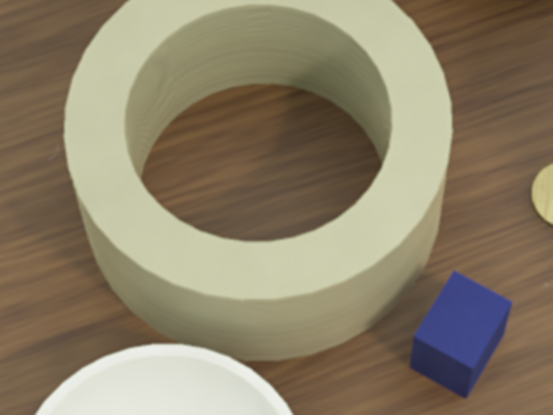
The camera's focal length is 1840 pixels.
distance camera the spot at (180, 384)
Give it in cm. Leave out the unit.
52.1
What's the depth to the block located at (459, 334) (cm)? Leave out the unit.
51.4
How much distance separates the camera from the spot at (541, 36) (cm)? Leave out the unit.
58.5
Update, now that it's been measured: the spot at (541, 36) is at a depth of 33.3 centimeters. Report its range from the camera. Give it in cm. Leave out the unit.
33.3
